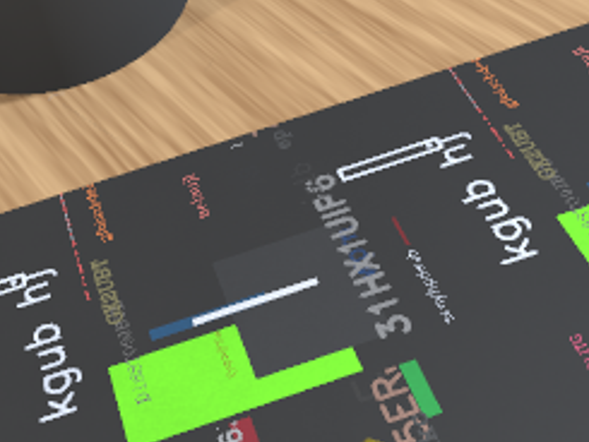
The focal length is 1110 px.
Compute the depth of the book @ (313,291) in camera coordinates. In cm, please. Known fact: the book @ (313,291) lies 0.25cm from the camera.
That 0.25cm doesn't fit this picture. I'd estimate 19.2cm.

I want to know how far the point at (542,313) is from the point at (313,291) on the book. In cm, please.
roughly 3.7cm

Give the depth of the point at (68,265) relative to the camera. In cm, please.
The point at (68,265) sits about 20.1cm away.

